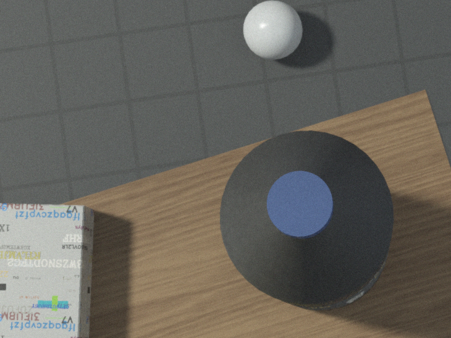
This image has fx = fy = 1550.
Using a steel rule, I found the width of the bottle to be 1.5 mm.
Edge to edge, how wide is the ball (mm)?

~38 mm

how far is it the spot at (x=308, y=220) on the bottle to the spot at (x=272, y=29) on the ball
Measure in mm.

~310 mm

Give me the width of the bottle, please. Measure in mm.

It looks closer to 87 mm, so I'd double-check that 1.5 mm.

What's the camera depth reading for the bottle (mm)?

~702 mm

